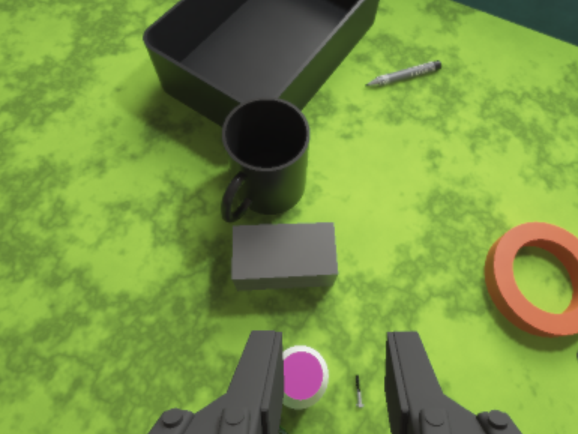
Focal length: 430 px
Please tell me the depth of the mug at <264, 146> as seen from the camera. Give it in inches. Roughly 18.6 inches.
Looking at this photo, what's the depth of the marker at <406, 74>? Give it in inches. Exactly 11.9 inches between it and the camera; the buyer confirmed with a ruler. 11.9 inches.
